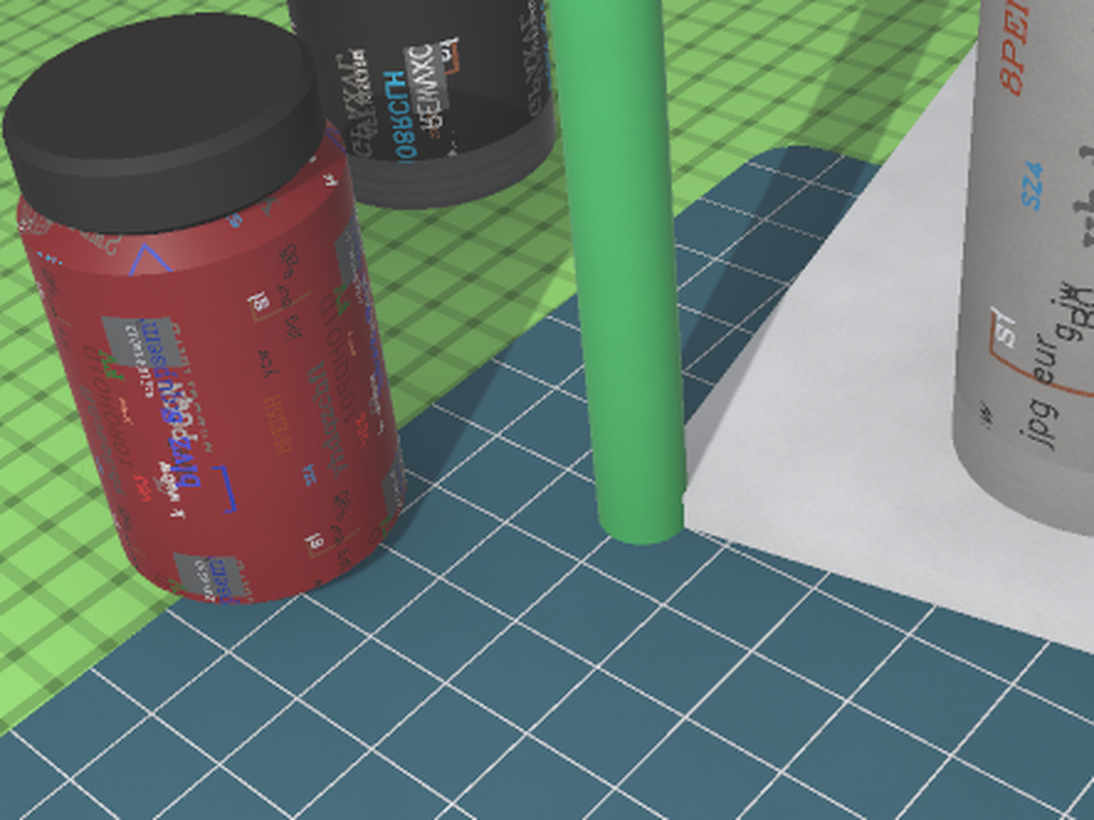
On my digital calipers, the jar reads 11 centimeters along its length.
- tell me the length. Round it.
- 11 centimeters.
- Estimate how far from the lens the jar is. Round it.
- About 29 centimeters.
